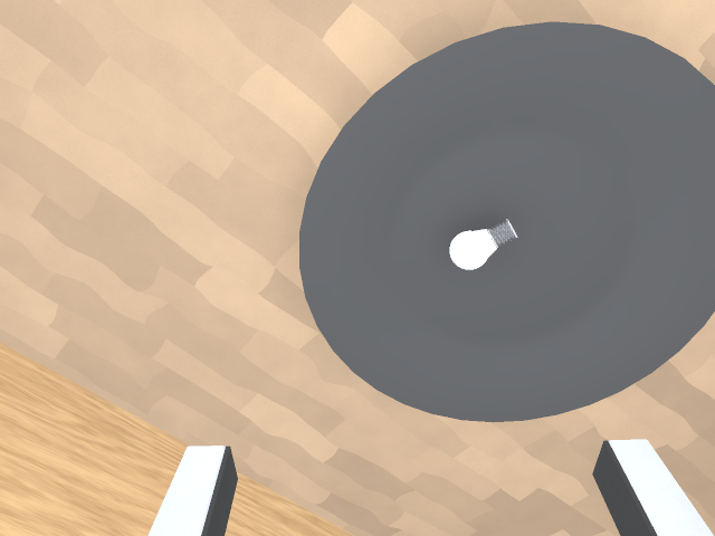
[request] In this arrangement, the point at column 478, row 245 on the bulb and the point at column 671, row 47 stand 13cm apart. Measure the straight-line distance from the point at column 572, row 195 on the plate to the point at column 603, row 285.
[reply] 6.4cm
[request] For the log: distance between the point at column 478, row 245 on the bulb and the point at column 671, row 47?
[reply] 13cm
